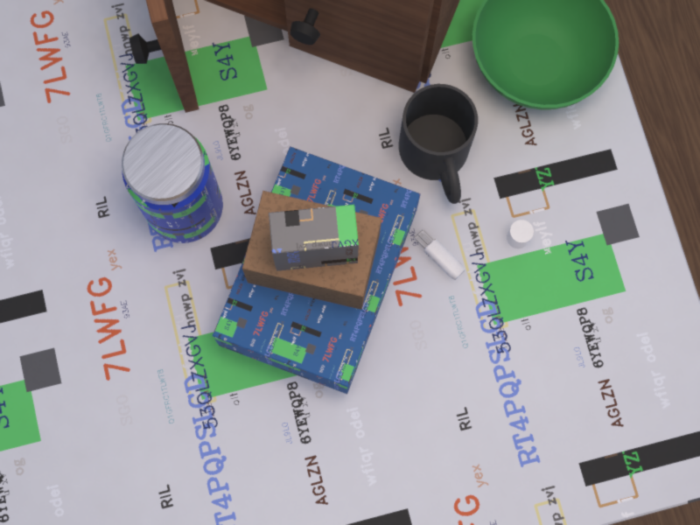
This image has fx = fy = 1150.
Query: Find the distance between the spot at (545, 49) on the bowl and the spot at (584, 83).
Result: 57 mm
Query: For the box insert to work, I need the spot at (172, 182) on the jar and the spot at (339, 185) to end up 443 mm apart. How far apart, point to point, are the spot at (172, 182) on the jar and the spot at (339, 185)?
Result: 164 mm
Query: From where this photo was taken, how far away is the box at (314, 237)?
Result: 912 mm
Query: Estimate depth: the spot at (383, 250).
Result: 1041 mm
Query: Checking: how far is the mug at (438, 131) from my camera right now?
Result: 1126 mm
